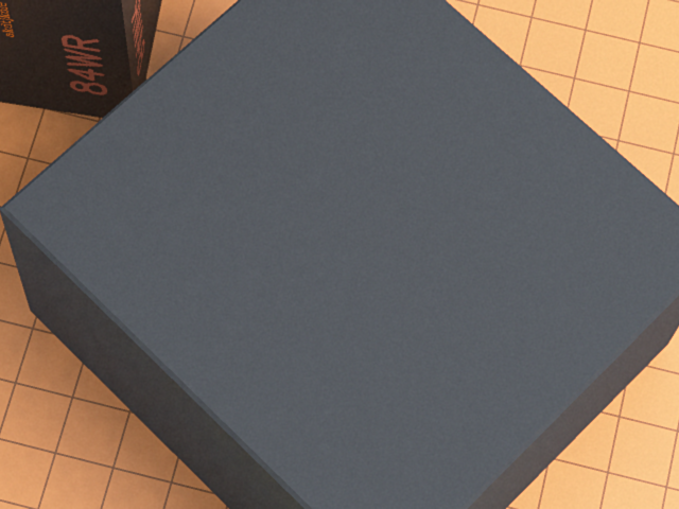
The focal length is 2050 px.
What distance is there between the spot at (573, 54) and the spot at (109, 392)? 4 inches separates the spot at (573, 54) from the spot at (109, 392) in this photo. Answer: I get 4 inches.
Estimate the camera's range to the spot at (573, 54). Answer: 14.3 inches.
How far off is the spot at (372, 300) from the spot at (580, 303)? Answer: It comes to 1.2 inches.
